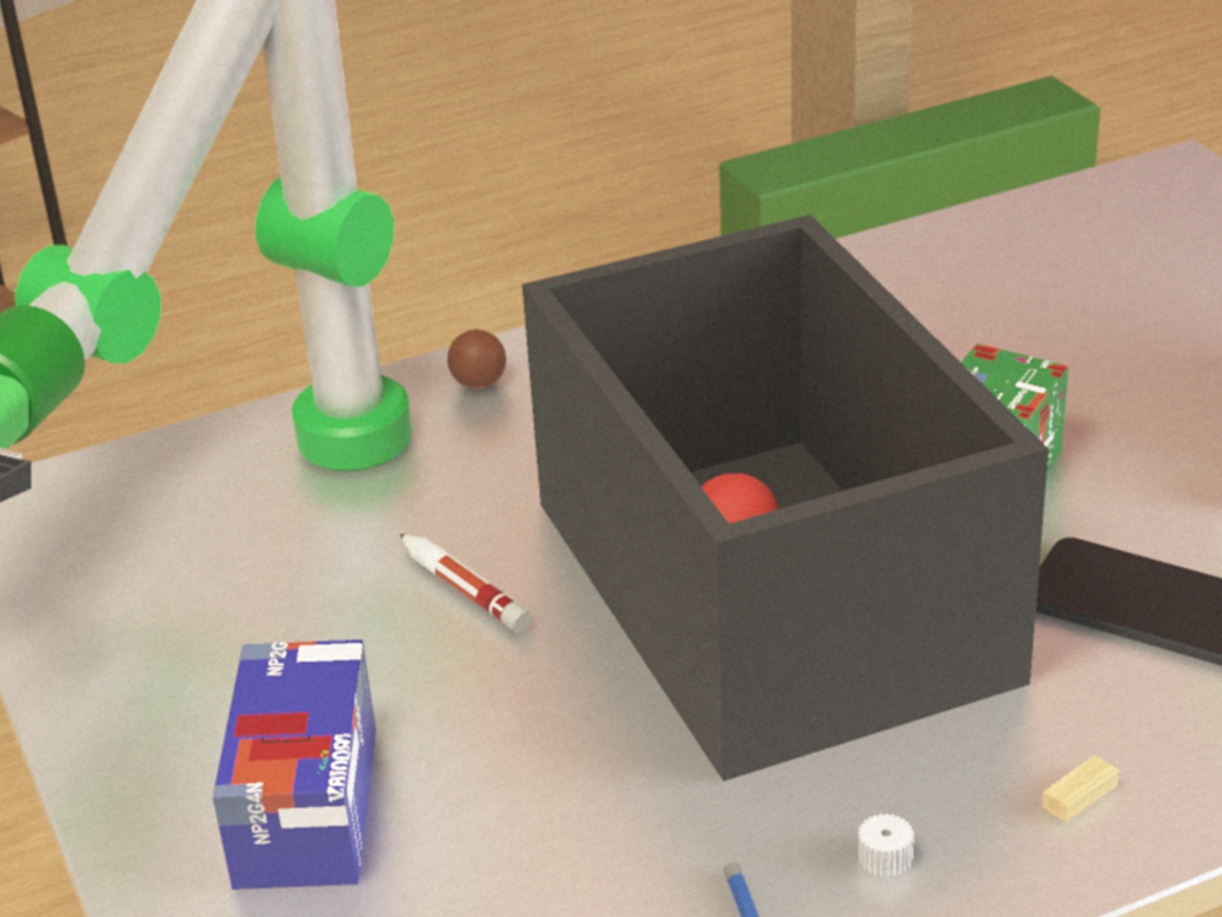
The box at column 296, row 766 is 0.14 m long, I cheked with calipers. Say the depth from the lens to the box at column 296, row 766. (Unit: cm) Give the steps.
Real size = 14.0 cm (as stated)
Edge pixels: (294, 643), (294, 886)
Size in pixels = 886 - 643 = 243 px
Focal length ≈ 2260 px
Distance from the camera = focal length * real size / size in pixels = 2260 * 14.0 / 243 = 130.2 cm
